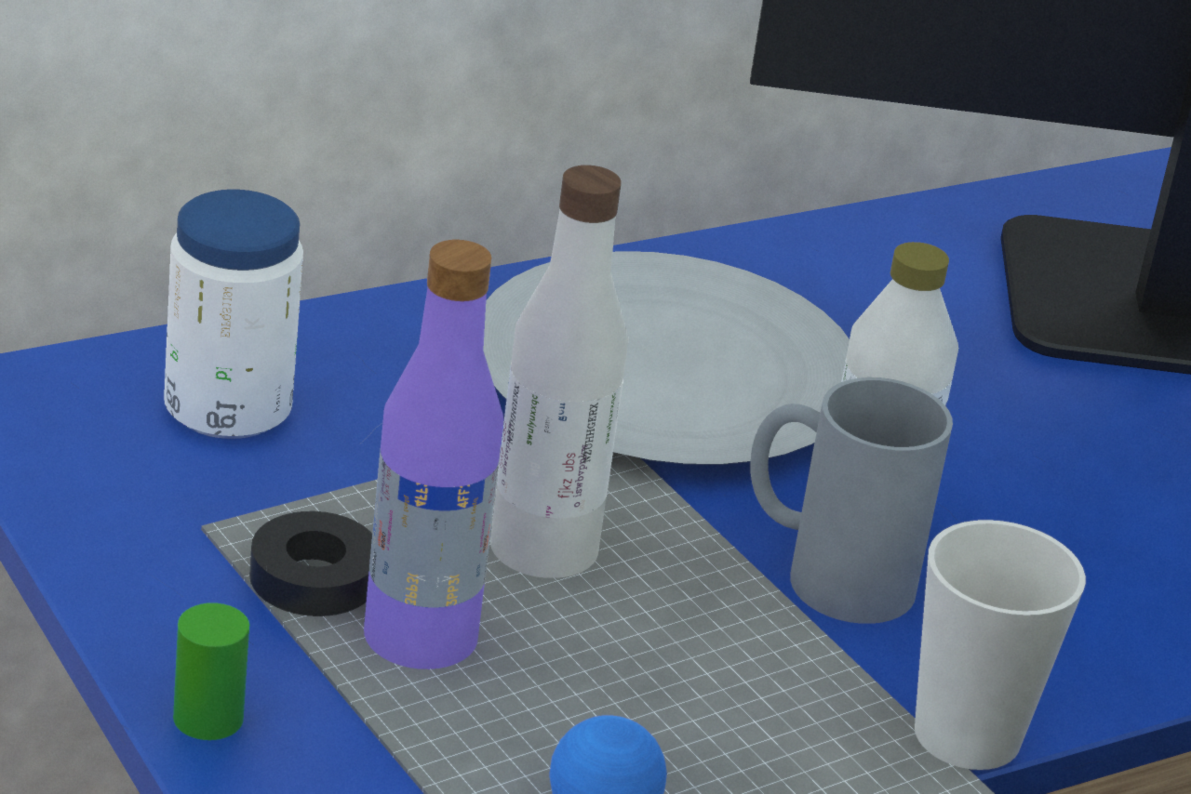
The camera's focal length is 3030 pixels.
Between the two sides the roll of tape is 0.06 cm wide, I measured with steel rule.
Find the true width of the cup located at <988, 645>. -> 0.07 m.
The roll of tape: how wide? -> Roughly 0.06 m. The 0.06 cm figure must have the wrong number or unit.
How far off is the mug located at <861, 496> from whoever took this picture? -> 1.6 m.
